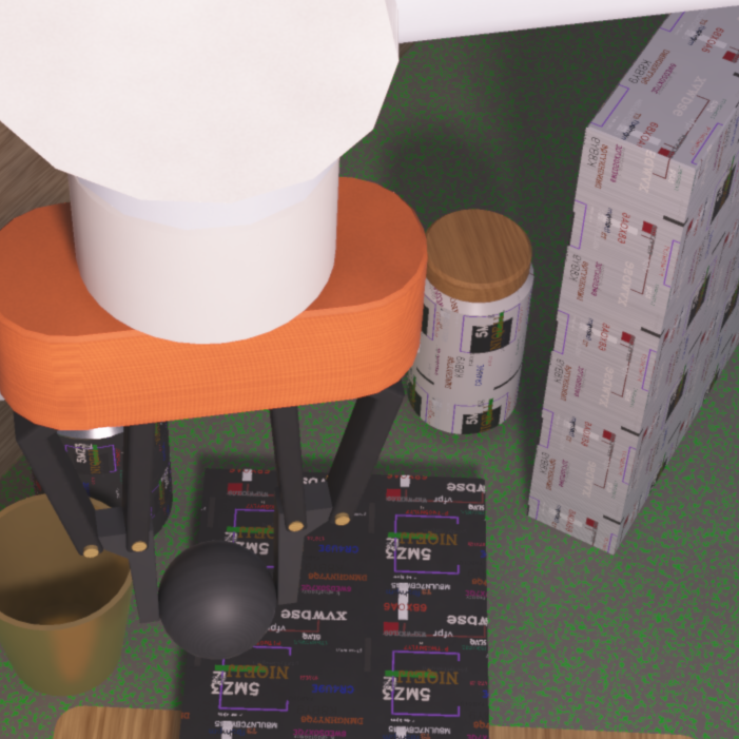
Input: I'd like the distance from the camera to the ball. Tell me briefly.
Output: The ball sits 66.7 cm from the camera.
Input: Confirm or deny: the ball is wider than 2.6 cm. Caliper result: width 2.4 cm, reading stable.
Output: no
